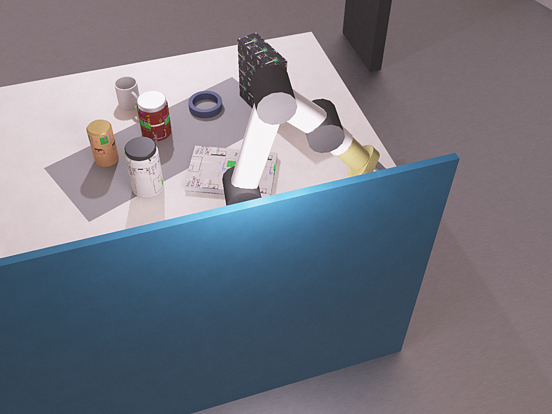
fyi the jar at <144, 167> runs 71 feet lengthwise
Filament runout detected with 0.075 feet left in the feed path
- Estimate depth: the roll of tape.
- 6.3 feet
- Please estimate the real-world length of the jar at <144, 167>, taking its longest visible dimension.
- I think there's been a mix-up: it looks like 0.5 feet, not 71 feet.
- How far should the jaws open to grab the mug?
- 0.2 feet
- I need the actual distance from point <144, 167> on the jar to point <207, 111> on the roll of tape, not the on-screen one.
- 1.2 feet
